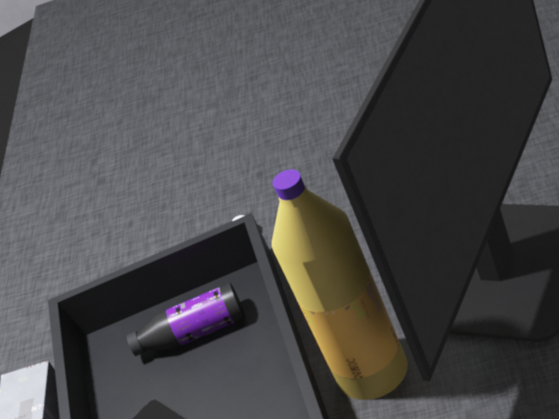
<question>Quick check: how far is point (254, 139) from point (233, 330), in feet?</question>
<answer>1.3 feet.</answer>
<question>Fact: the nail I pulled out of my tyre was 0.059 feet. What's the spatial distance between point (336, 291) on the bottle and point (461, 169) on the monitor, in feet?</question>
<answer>0.6 feet.</answer>
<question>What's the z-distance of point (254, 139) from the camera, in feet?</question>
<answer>6.1 feet.</answer>
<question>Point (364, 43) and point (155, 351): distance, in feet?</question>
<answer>2.2 feet.</answer>
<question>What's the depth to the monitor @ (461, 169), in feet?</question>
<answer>4.3 feet.</answer>
